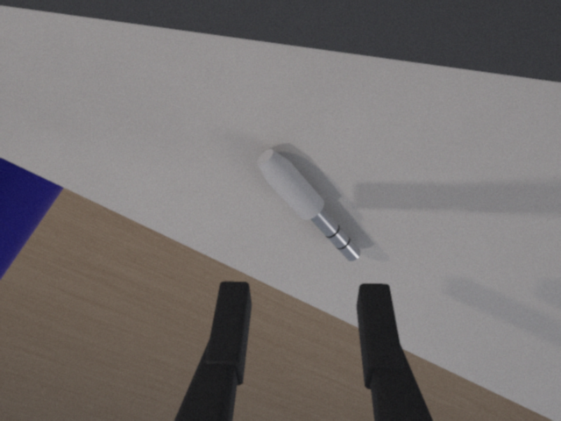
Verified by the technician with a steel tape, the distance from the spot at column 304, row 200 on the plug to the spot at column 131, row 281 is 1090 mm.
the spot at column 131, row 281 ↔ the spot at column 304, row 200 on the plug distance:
1090 mm.
